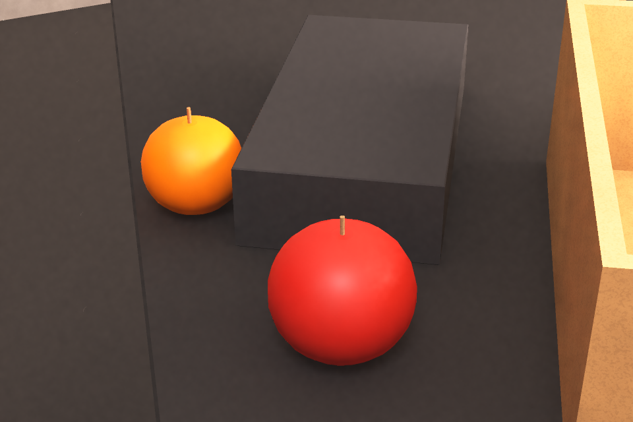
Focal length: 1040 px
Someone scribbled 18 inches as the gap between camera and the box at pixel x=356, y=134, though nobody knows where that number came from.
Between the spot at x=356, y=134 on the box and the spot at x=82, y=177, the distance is 70 inches.
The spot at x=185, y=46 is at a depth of 36 inches.
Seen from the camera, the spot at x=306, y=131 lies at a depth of 26 inches.
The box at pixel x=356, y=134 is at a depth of 25 inches.
